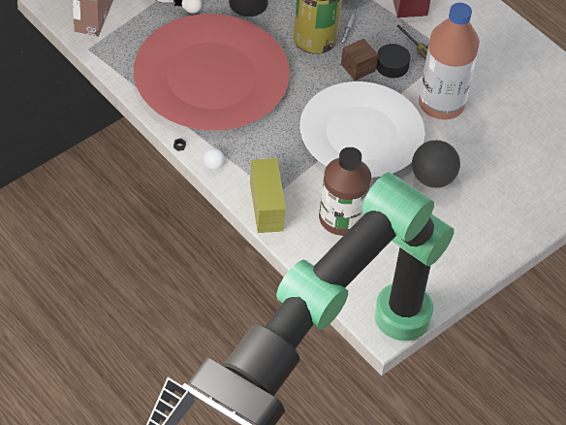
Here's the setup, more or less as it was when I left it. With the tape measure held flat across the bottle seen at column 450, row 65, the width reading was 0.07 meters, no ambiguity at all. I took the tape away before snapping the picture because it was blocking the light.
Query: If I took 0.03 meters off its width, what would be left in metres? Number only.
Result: 0.04
